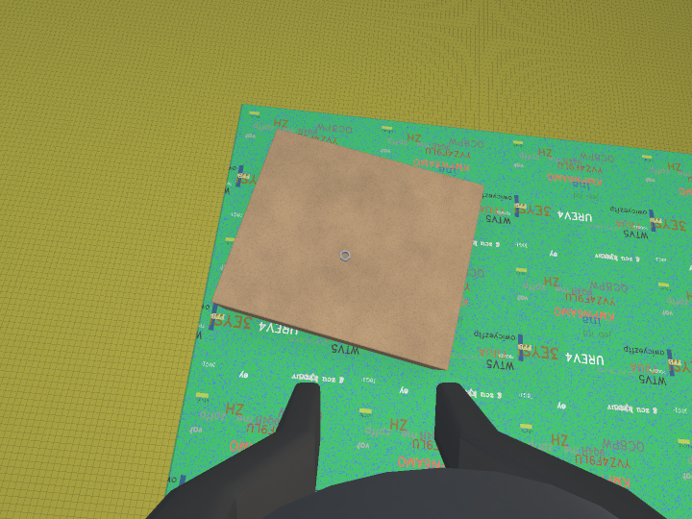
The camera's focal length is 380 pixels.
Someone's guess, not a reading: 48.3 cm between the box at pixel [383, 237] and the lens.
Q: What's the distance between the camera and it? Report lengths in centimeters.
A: approximately 37.4 centimeters
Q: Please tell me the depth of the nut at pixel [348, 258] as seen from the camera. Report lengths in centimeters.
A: approximately 36.1 centimeters
